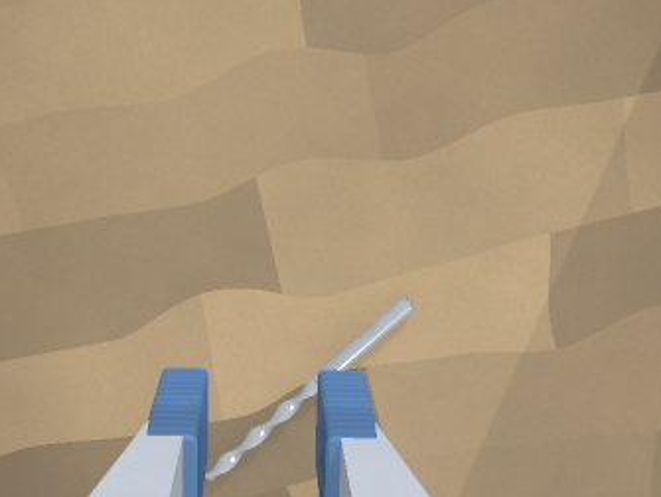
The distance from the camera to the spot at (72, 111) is 19.2 cm.
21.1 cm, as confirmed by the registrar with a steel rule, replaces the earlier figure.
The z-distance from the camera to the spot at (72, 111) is 21.1 cm.
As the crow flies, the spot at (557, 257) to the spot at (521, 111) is 3.7 cm.
